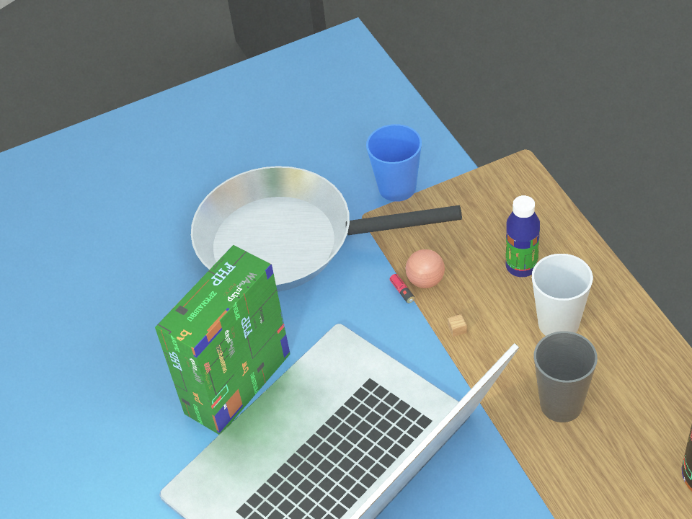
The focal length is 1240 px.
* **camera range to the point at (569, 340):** 5.3ft
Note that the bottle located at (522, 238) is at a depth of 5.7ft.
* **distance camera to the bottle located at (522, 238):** 5.7ft
